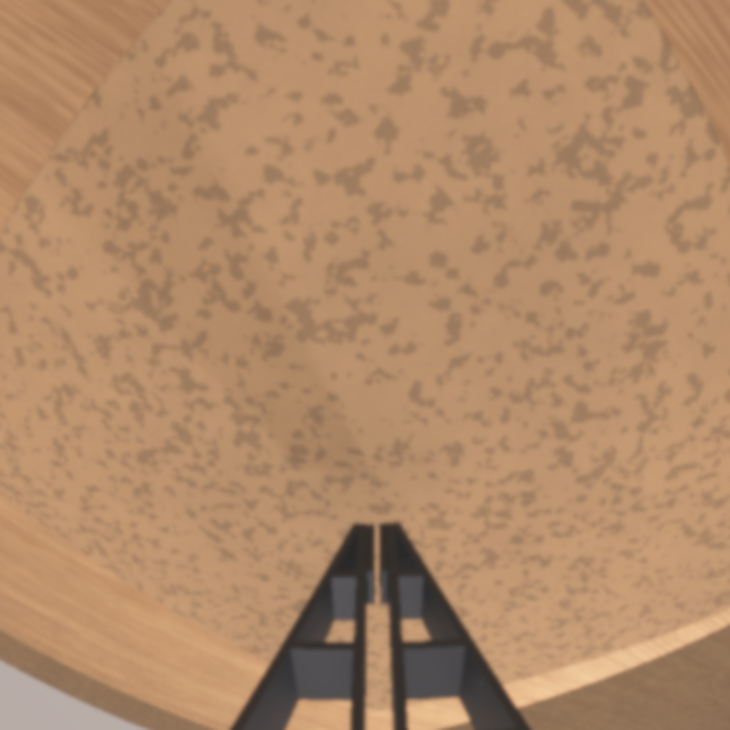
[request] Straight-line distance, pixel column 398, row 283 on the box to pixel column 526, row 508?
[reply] 0.074 meters.
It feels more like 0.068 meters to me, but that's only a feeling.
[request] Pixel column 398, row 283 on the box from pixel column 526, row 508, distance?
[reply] 0.074 meters.
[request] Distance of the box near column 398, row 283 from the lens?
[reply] 0.107 meters.
